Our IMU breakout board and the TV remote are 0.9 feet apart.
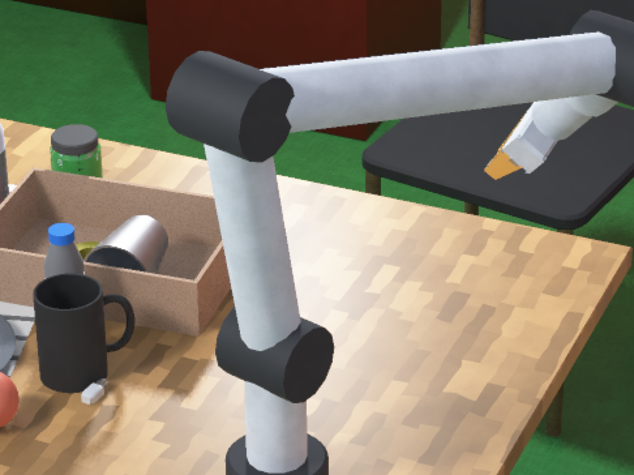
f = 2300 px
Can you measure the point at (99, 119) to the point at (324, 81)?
9.8 feet.
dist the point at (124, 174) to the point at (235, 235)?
2.7 feet.
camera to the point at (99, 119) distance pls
17 feet.
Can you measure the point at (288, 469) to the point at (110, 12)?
10.8 feet.
